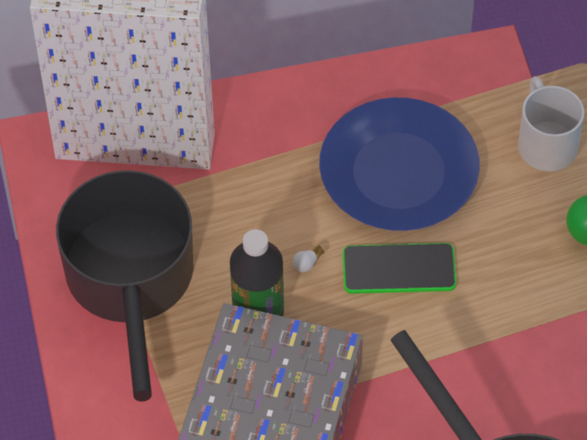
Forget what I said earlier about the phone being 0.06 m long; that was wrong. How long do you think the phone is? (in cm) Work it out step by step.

Distance from the camera ≈ 296.8 cm
Edges: (343, 269), (454, 266)
Apparent span = √((454 − 343)² + (269 − 266)²) = 111 px
Focal length ≈ 2330 px
Real span = distance from the camera × apparent span / focal length = 296.8 × 111 / 2330 = 14.1 cm
